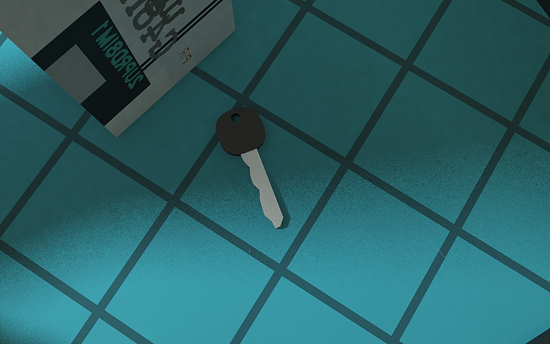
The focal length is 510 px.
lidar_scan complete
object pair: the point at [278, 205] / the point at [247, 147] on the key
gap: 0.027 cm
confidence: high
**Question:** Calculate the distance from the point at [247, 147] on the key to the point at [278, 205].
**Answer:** Roughly 0.027 m. The 0.027 cm figure must have the wrong number or unit.

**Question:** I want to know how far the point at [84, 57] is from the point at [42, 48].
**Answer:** 0.018 m

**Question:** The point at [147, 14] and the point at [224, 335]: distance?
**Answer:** 0.122 m

